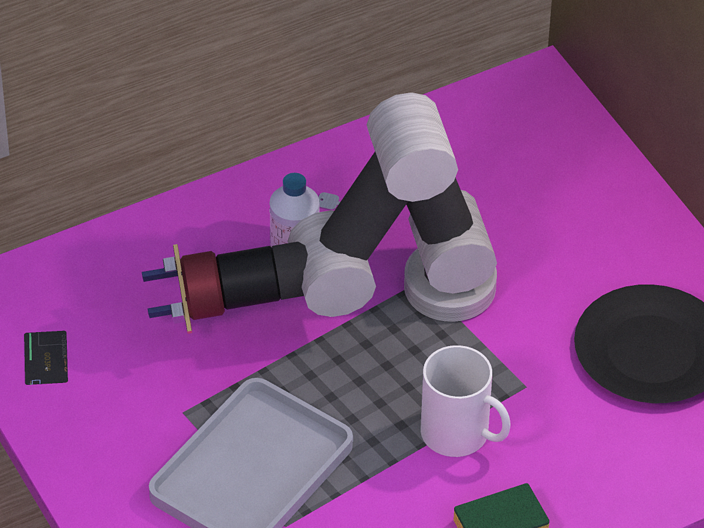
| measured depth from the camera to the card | 4.02 m |
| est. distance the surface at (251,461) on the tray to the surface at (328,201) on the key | 0.45 m |
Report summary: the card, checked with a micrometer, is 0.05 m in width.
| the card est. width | 0.05 m |
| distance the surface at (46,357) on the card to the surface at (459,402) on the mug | 0.51 m |
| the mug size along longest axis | 0.13 m |
